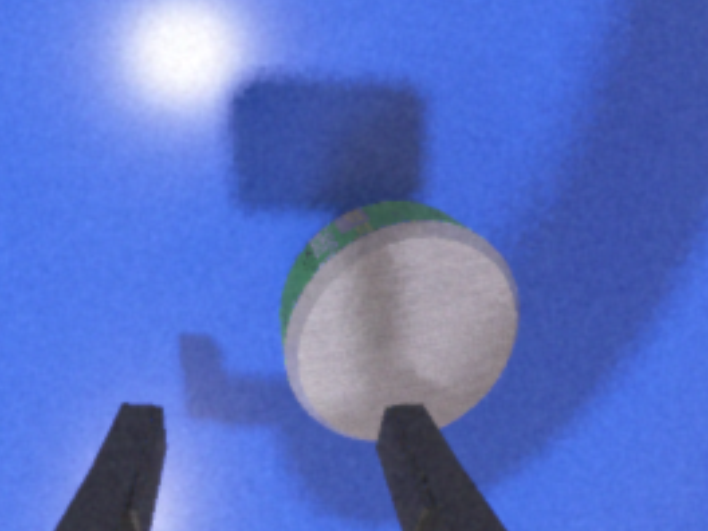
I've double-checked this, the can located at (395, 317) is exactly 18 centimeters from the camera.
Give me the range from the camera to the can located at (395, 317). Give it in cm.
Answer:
18 cm.
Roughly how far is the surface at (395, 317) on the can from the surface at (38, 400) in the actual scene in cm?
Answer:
Around 19.3 cm.
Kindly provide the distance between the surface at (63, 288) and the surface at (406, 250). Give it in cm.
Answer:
Around 15.5 cm.
